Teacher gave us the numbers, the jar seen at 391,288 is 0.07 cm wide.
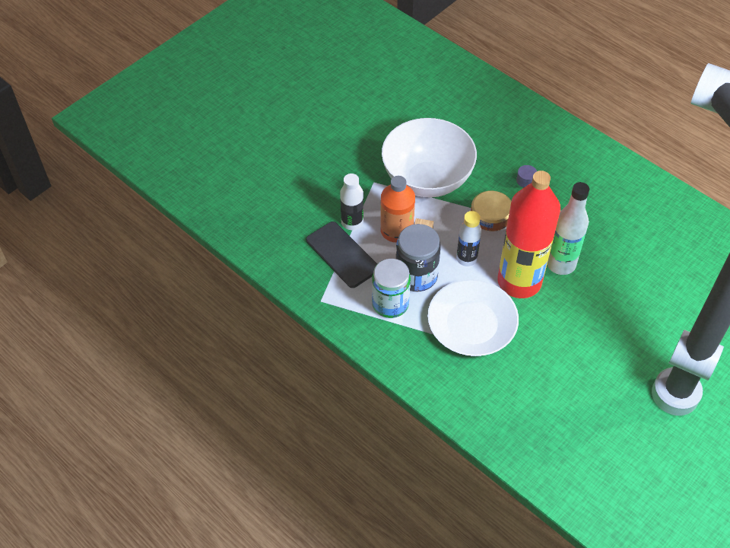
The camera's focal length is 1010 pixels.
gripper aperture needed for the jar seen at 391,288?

Roughly 0.07 meters. The 0.07 cm figure must have the wrong number or unit.

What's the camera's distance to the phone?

Roughly 2.02 meters from the viewpoint.

